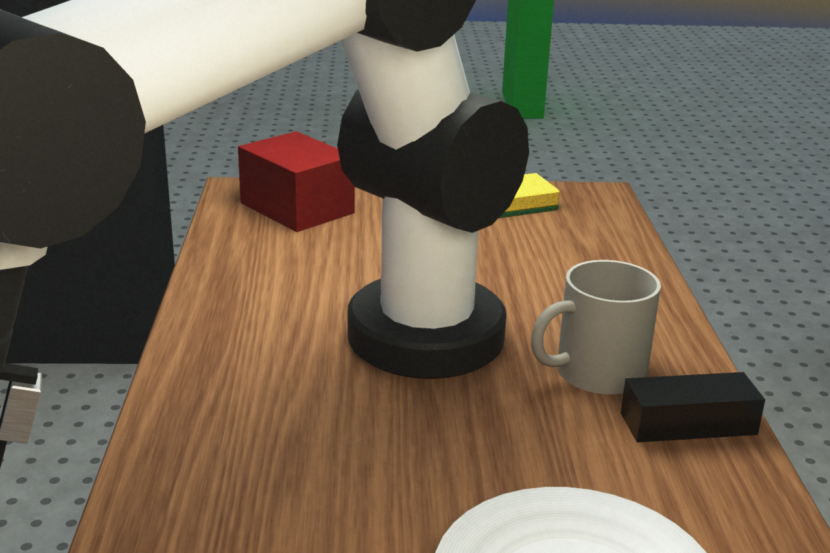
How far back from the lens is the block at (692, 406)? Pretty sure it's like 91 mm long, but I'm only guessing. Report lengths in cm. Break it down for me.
Real span ≈ 11.1 cm
Edge pixels: (620, 410), (764, 403)
Span in pixels = √((764 - 620)² + (410 - 403)²) = 144 px
Focal length ≈ 1060 px
Distance = focal length × real span / span in pixels = 1060 × 11.1 / 144 = 81.7 cm
